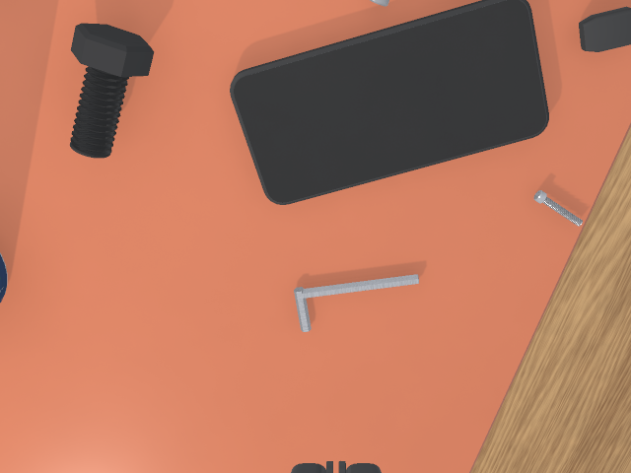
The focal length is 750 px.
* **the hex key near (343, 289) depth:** 409 mm
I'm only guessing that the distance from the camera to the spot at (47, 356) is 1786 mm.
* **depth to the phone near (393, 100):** 362 mm
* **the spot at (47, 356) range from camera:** 433 mm
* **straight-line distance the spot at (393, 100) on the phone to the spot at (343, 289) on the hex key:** 108 mm
